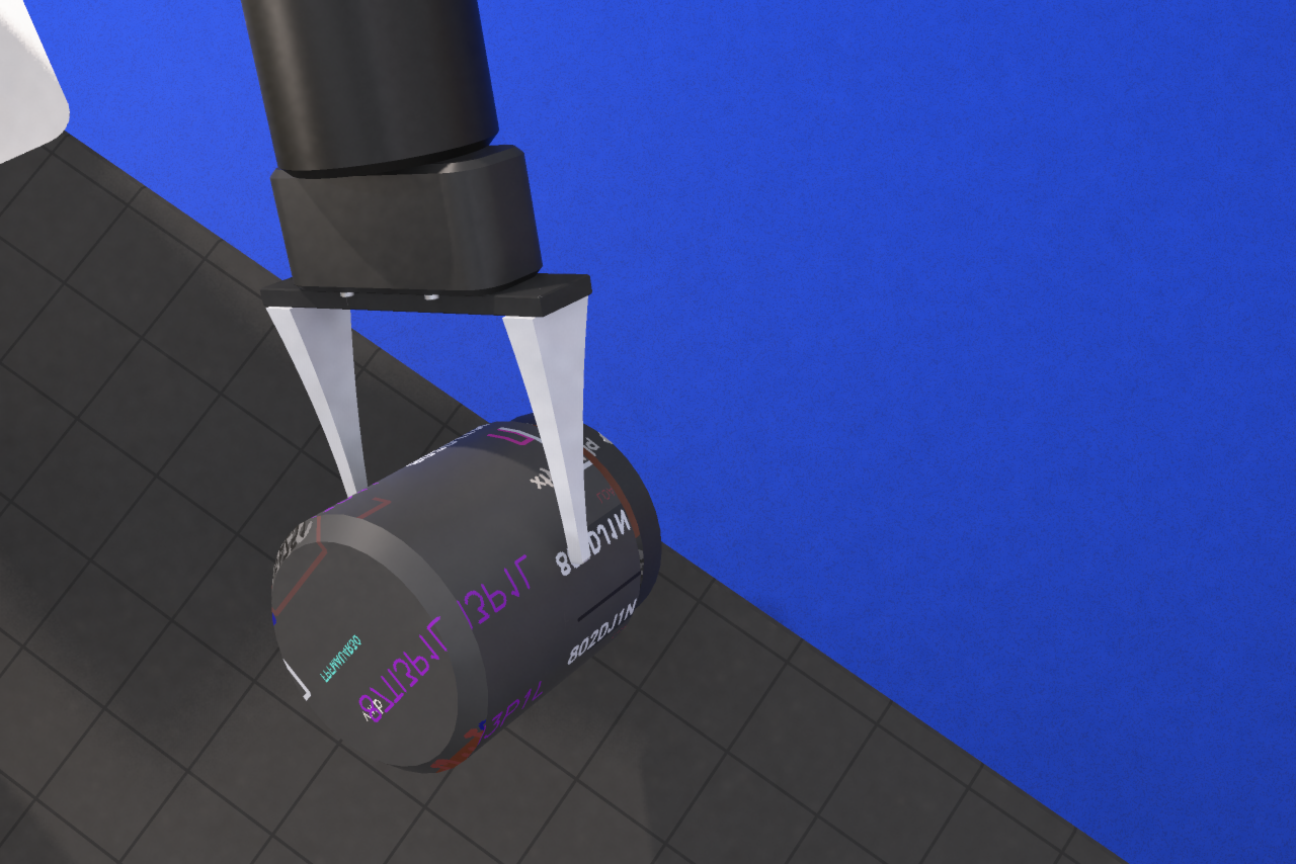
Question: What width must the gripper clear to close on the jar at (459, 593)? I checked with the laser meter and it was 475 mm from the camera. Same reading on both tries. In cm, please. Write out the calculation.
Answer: Depth ≈ 47.5 cm, as given
Endpoints: (405, 467), (535, 702)
Span in the image = √((535 - 405)² + (702 - 467)²) = 269 px
Focal length ≈ 1430 px
Actual span = depth × span in the image / focal length = 47.5 × 269 / 1430 = 8.9 cm
